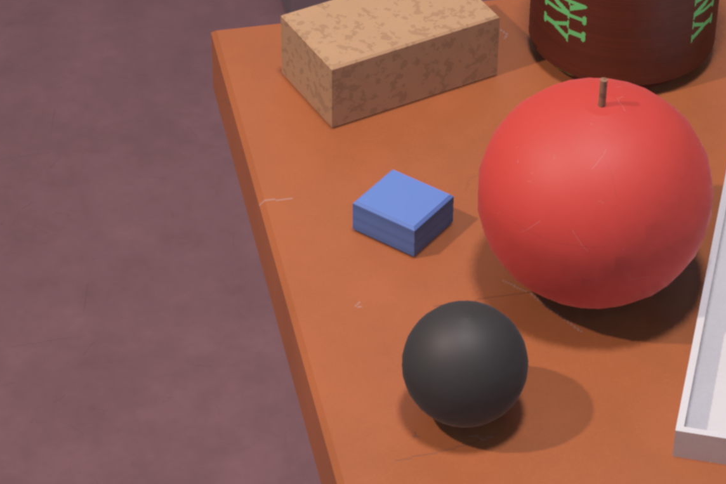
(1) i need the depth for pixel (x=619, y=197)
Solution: 79.5 cm
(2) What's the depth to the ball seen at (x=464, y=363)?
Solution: 77.2 cm
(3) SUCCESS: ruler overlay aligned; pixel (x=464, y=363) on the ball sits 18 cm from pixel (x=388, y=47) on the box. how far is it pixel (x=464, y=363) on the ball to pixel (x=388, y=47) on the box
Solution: 18 cm
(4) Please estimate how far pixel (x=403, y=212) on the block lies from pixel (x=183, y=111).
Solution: 167.1 cm
